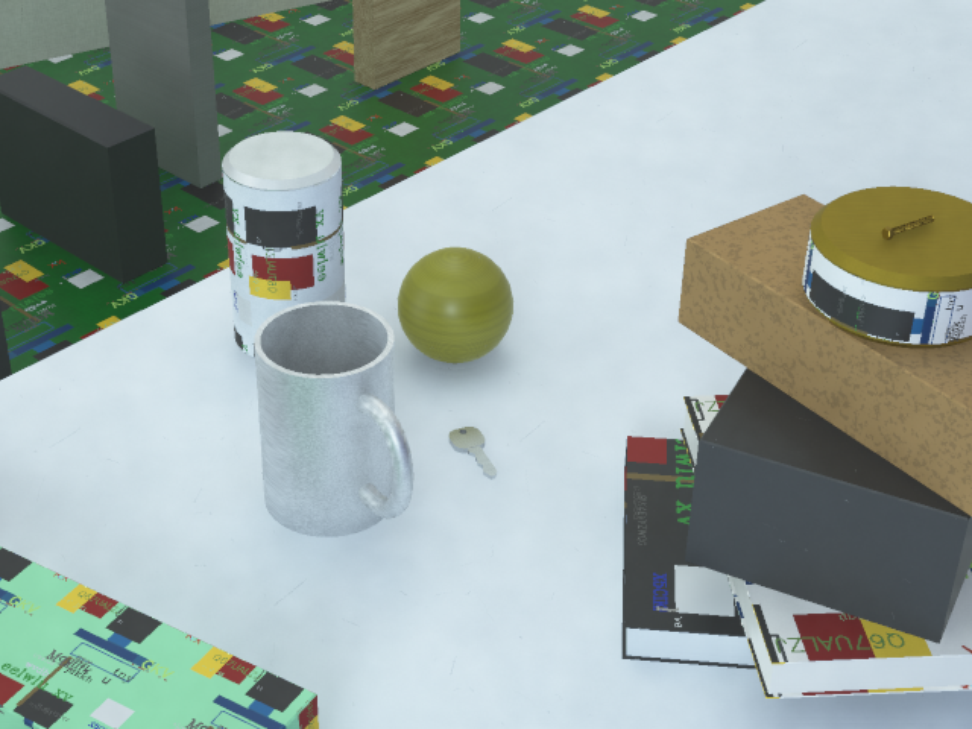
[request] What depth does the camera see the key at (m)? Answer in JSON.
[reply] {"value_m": 0.907}
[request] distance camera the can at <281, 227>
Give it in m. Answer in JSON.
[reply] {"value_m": 0.92}
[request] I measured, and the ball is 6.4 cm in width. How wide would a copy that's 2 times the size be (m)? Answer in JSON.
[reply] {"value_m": 0.128}
